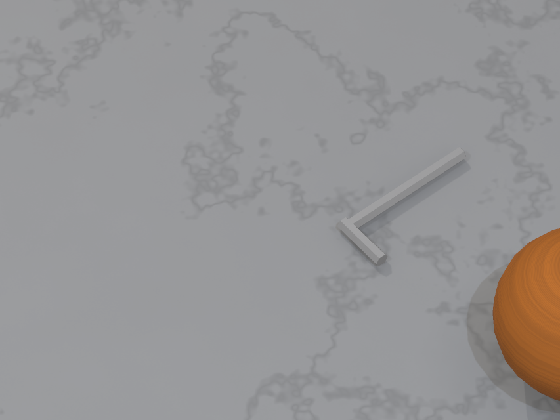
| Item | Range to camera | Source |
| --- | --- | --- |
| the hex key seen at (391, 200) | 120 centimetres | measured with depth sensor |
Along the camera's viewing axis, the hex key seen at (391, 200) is 120 centimetres out.
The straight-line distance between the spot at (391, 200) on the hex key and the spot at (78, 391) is 17 centimetres.
